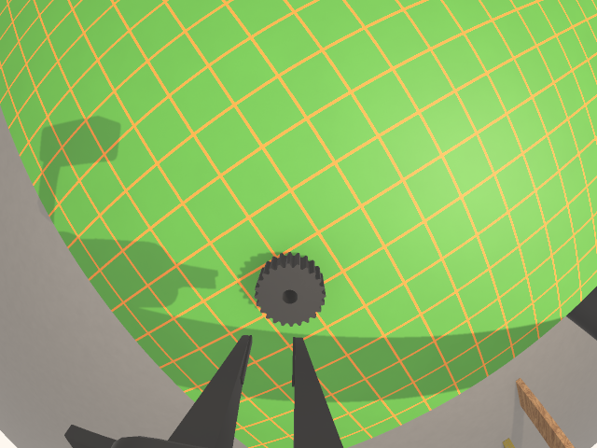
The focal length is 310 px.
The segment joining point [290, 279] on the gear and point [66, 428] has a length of 108.2 in.
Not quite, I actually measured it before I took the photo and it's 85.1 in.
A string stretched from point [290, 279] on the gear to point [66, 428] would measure 85.1 in.
